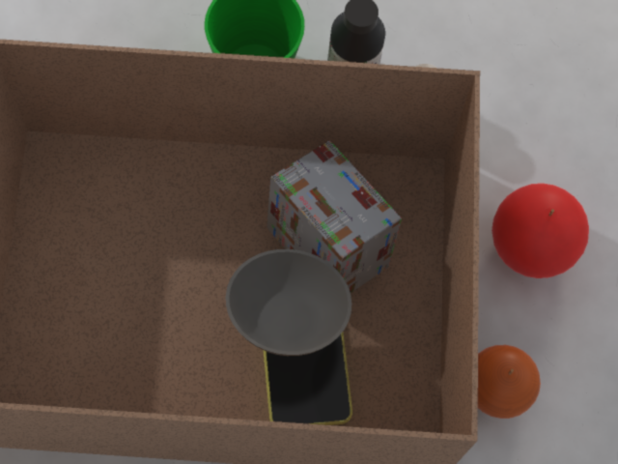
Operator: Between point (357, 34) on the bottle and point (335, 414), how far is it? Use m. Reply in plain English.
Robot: Around 0.331 m.
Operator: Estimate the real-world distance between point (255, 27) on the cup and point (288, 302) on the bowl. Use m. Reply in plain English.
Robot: That's roughly 0.285 m.
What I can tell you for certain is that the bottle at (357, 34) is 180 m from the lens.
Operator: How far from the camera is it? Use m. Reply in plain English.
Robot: About 1.06 m, going by the photo. Is 180 m a typo?
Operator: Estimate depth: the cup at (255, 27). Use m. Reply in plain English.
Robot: I'd say 1.142 m.
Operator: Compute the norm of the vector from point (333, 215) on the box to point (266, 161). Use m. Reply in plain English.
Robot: That's roughly 0.145 m.
